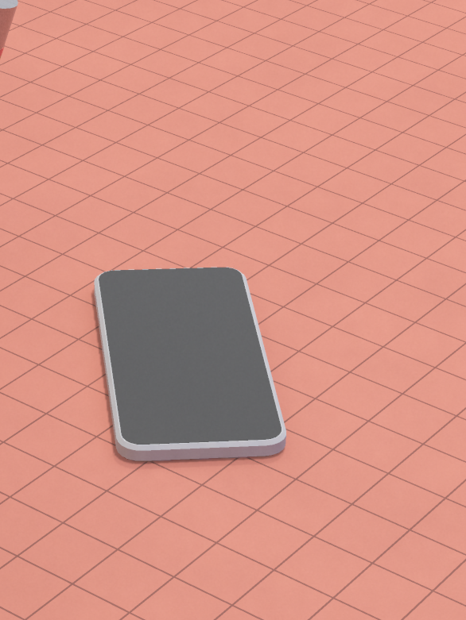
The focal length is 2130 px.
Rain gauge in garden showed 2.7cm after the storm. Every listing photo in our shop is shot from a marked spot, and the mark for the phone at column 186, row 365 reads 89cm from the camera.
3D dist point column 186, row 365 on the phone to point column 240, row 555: 12cm
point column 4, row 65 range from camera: 115.7cm
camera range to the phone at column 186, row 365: 89cm
